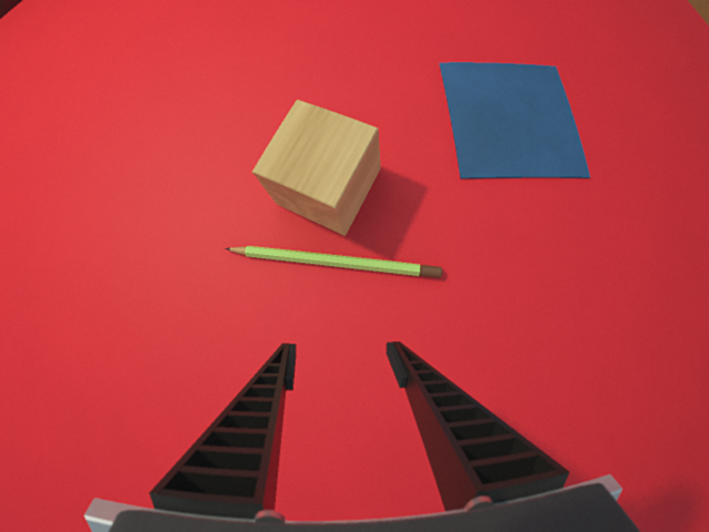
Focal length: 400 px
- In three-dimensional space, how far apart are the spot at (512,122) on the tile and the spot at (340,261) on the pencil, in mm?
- roughly 164 millimetres
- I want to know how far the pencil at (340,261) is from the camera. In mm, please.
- About 251 millimetres from the camera.
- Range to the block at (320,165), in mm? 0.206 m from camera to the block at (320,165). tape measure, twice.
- 206 millimetres.
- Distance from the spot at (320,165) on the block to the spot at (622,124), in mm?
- It comes to 243 millimetres.
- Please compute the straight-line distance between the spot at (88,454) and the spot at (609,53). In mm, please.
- Straight line: 544 millimetres.
